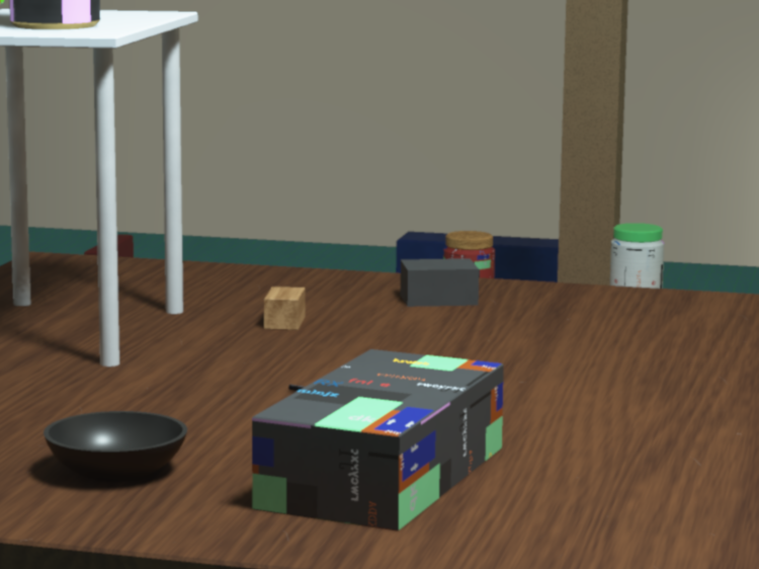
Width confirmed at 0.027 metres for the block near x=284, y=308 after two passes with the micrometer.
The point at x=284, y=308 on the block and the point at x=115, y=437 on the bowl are 0.307 metres apart.
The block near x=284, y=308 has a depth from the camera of 1.389 metres.
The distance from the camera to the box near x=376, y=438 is 0.979 metres.
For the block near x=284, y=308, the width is 0.027 metres.
